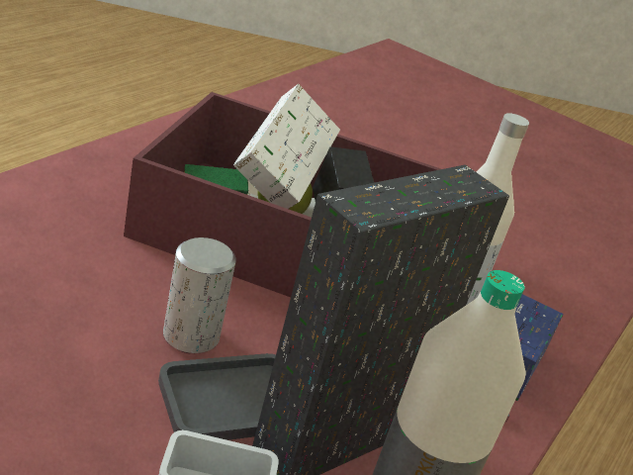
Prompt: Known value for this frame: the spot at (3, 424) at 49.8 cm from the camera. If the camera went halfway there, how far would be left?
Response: 24.9 cm

